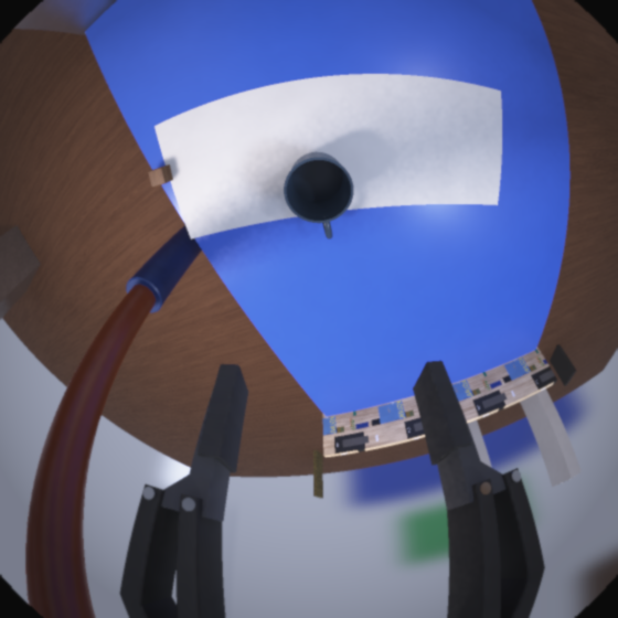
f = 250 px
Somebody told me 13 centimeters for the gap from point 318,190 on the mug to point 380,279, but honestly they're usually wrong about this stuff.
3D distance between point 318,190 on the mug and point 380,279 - 19.2 centimeters
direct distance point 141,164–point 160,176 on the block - 102.7 centimeters
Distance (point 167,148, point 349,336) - 48.4 centimeters
